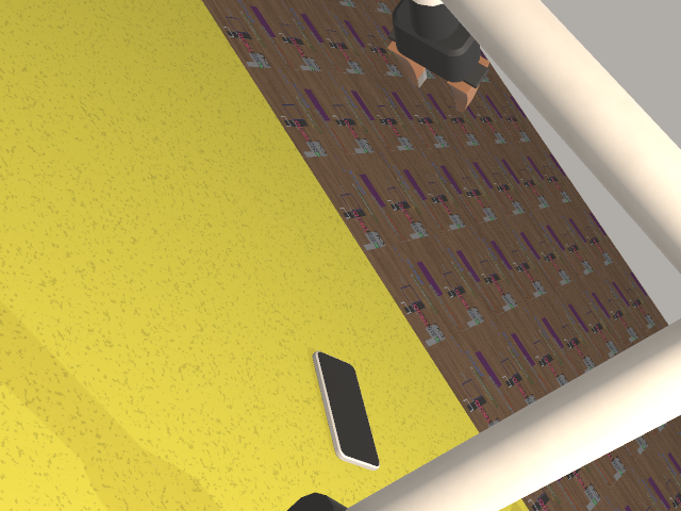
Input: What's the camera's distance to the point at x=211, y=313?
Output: Estimated at 124.4 cm.
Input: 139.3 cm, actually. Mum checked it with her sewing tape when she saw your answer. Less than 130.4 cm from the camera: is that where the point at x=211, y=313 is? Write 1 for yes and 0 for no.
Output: 0
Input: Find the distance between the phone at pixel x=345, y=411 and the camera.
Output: 147.2 cm from the camera.
